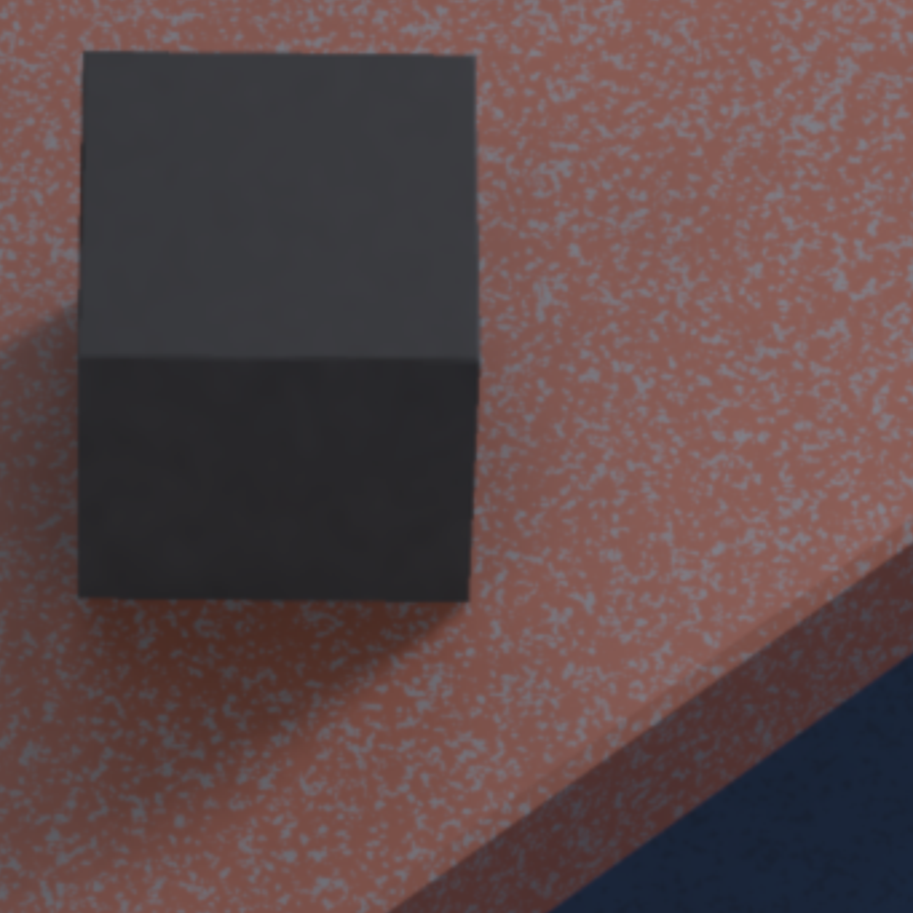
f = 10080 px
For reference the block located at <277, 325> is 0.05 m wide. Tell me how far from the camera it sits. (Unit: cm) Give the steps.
Physical size ≈ 5.0 cm, as given
Opposite edges: (78, 326), (477, 326)
Size in pixels = 477 - 78 = 399 px
Depth = focal length * physical size / size in pixels = 10080 * 5.0 / 399 = 126.3 cm
